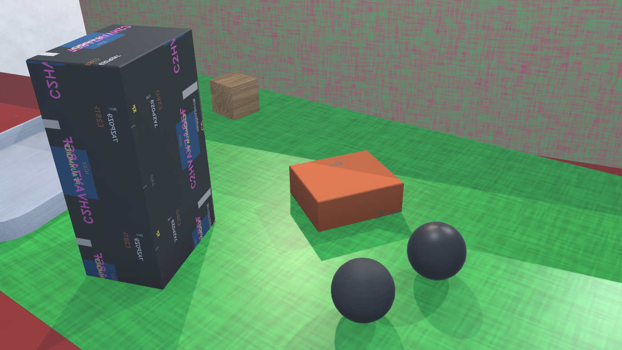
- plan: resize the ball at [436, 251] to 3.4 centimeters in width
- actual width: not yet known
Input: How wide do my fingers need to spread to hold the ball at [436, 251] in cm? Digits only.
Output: 4.1
